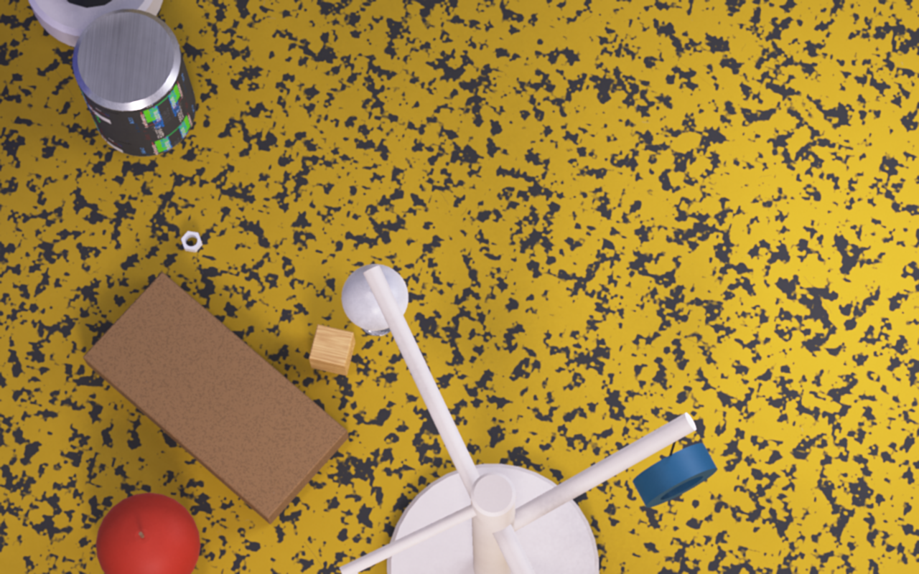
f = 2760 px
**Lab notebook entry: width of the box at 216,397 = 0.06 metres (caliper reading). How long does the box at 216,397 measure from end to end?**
0.13 metres.

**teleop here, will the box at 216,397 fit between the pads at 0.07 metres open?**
Yes.

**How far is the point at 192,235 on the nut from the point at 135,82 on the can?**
0.1 metres.

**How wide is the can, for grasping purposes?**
0.05 metres.

